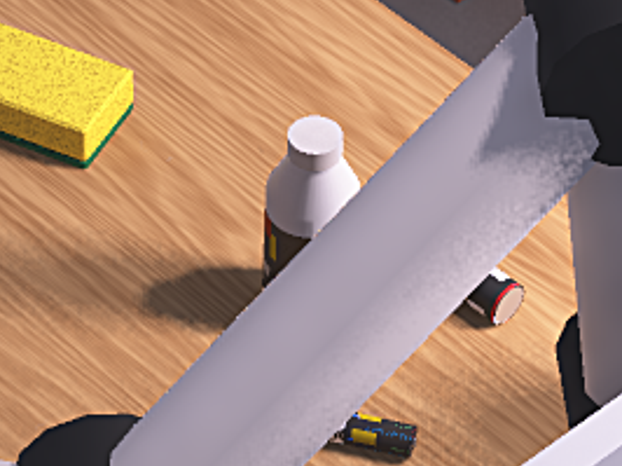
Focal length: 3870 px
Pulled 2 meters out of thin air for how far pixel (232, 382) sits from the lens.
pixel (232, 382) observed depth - 1.76 meters.
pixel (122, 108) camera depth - 2.28 meters.
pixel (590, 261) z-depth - 1.85 meters.
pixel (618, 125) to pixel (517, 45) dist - 0.06 meters.
